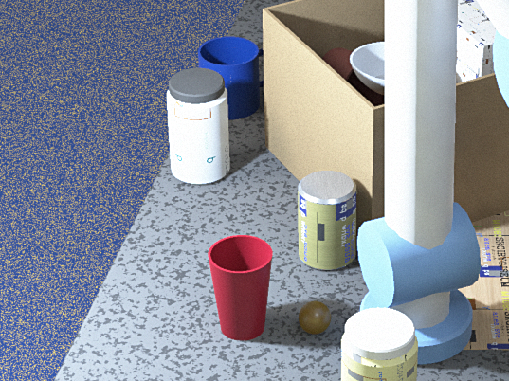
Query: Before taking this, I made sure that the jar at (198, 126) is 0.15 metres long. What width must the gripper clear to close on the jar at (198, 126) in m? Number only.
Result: 0.08
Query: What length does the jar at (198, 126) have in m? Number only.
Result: 0.15
